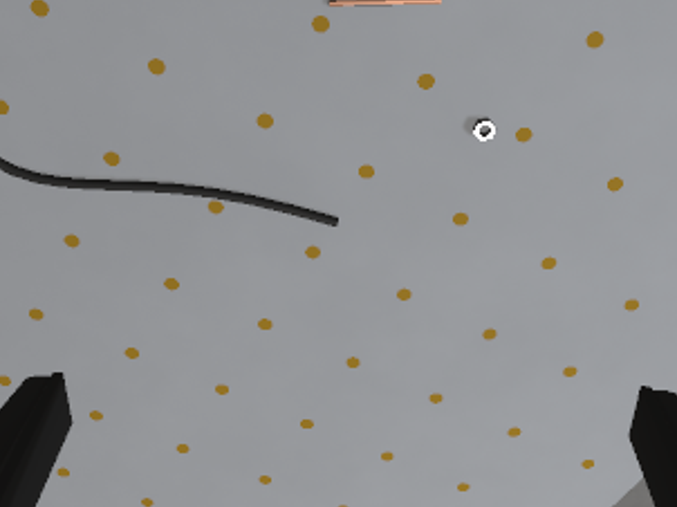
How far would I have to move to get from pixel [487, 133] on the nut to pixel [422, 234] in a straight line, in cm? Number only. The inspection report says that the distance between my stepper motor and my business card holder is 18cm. 6.9
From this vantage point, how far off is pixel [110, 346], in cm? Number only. 47.5
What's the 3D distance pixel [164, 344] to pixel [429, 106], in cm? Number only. 21.2
